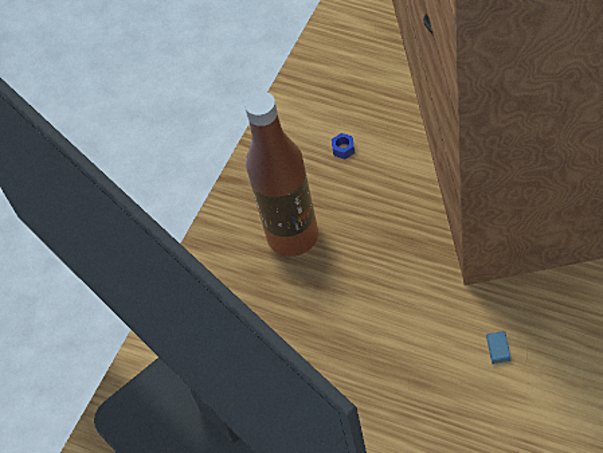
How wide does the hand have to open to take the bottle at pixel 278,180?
About 57 mm.

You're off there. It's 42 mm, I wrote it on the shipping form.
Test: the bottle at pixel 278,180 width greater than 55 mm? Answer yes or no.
No.

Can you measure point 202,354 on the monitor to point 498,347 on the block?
About 295 mm.

